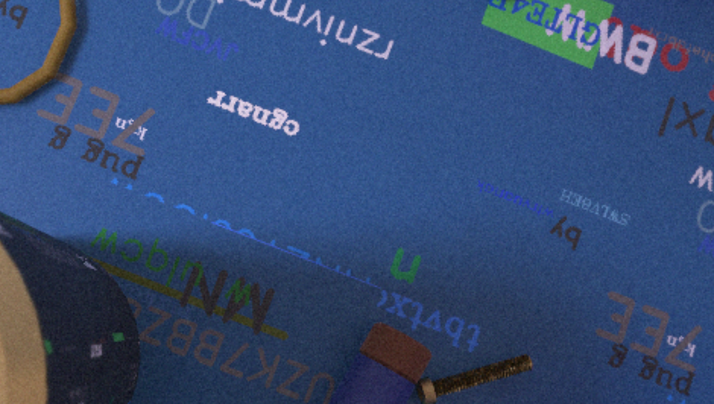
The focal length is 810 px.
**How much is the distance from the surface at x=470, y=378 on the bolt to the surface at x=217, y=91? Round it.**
11 centimetres.

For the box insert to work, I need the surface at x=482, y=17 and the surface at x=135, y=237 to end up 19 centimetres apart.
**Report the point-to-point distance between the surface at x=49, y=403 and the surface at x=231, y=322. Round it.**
12 centimetres.

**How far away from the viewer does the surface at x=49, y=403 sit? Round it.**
10 centimetres.

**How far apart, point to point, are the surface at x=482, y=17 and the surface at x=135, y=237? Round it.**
12 centimetres.

